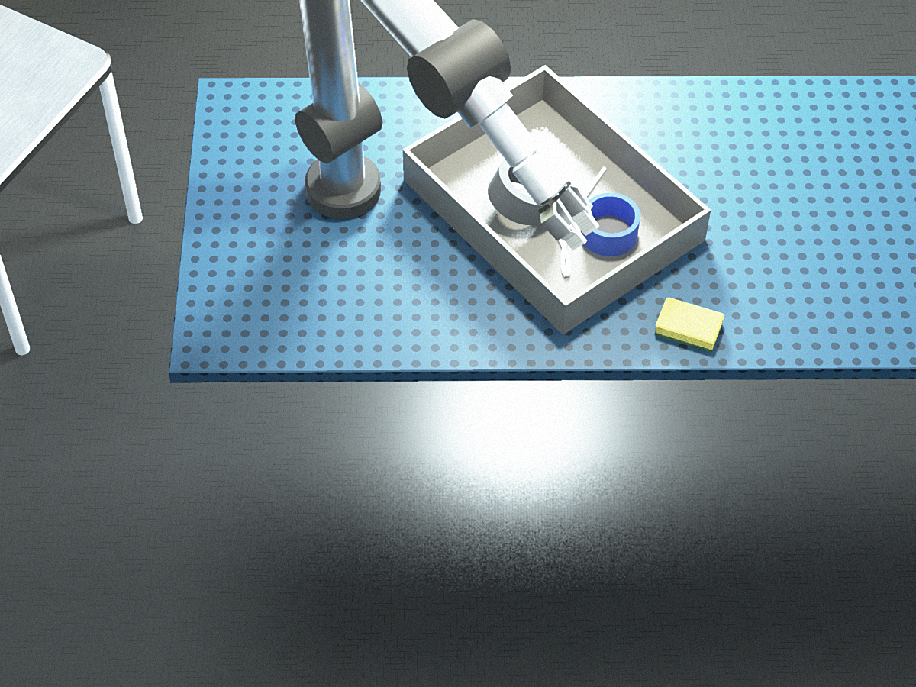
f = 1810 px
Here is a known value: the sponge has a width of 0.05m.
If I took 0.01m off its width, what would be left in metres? 0.04m.
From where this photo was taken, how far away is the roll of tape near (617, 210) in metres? Roughly 2.27m.
